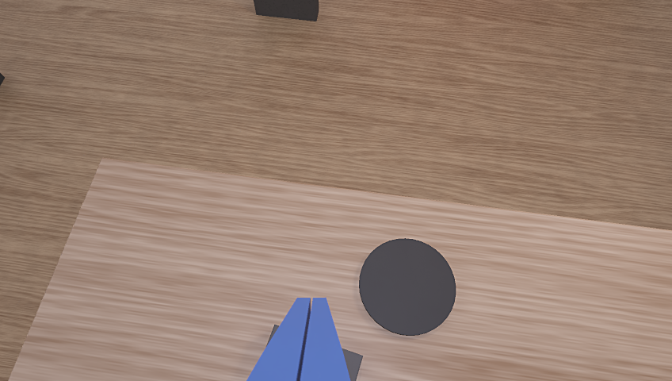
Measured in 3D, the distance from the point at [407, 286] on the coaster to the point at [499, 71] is 1436mm.
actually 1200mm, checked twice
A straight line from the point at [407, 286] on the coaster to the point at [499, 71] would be 1200mm long.
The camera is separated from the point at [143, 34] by 1392mm.
